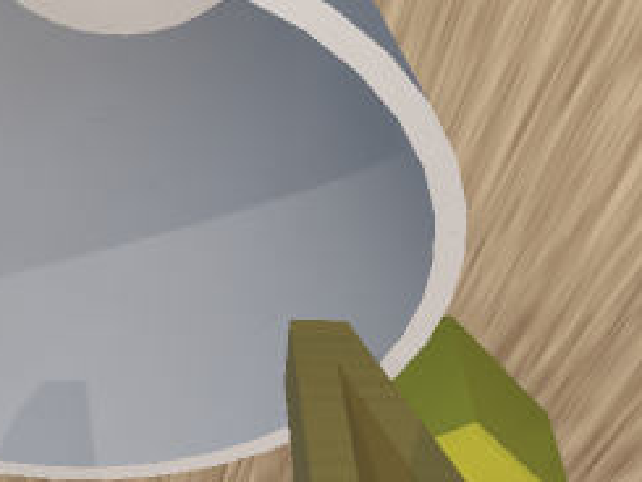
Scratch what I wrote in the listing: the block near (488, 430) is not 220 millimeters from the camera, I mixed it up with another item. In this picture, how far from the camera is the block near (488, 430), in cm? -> 22.1 centimetres
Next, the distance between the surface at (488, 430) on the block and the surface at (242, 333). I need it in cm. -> 10.6 centimetres
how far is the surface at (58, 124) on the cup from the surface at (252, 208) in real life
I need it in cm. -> 3.7 centimetres
